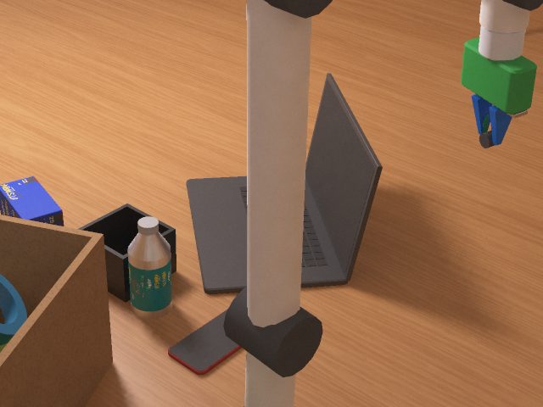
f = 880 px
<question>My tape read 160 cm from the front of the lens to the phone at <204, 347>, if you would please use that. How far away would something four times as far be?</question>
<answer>640 cm</answer>
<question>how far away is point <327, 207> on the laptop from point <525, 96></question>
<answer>62.8 cm</answer>
